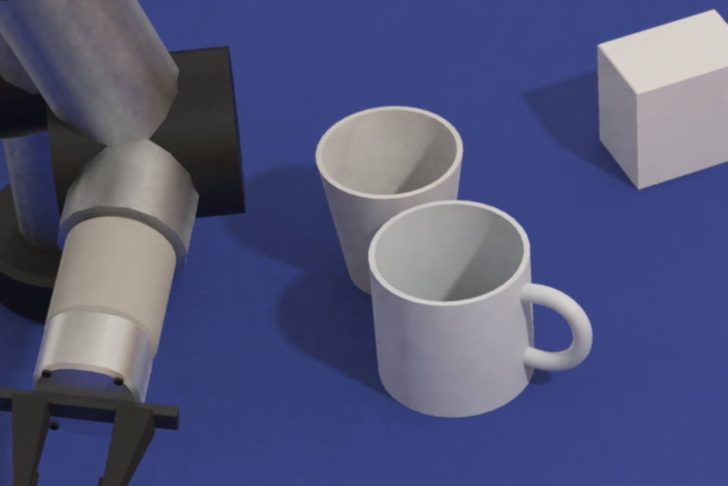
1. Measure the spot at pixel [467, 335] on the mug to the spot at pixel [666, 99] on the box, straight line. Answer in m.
0.22
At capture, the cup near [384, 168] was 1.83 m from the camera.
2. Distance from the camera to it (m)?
1.83
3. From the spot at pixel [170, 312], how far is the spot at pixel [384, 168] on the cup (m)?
0.15
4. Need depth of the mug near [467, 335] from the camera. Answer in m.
1.7
